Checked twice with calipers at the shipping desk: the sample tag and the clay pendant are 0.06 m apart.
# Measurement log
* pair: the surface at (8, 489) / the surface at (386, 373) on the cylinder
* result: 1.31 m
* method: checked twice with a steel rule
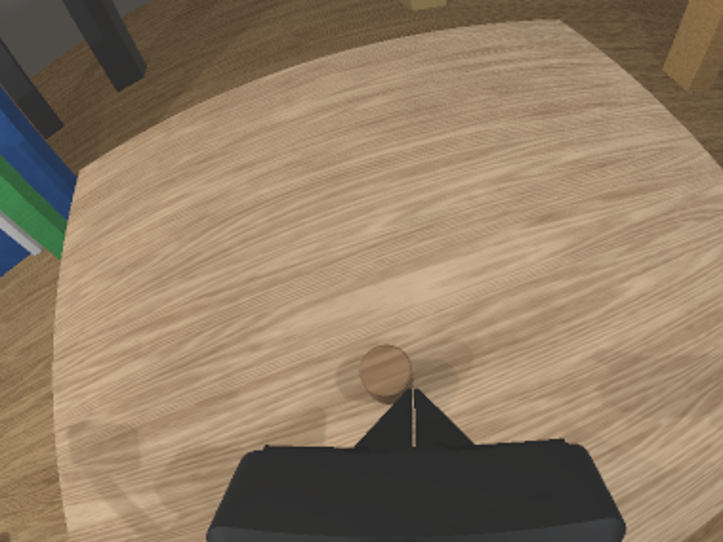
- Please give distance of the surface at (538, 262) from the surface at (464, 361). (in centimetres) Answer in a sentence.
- I get 8.2 cm.
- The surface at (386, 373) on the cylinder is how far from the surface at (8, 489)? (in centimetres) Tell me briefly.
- According to the information above, 131 cm.
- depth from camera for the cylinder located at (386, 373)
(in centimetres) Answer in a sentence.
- The camera is 19.1 cm from the cylinder located at (386, 373).
